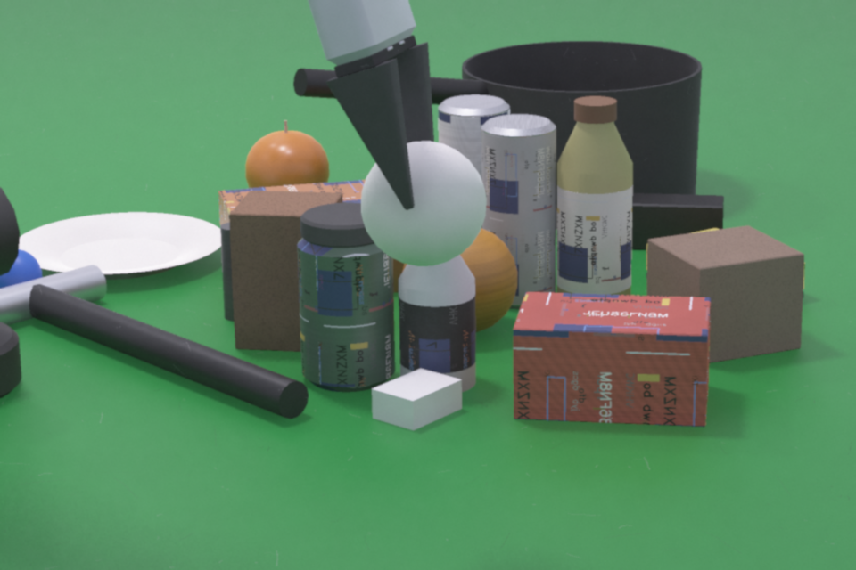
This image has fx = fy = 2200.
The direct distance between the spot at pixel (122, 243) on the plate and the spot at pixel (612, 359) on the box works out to 53 cm.
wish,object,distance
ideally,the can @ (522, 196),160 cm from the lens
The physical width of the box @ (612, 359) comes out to 12 cm.
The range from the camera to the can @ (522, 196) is 156 cm.
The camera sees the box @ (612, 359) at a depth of 136 cm.
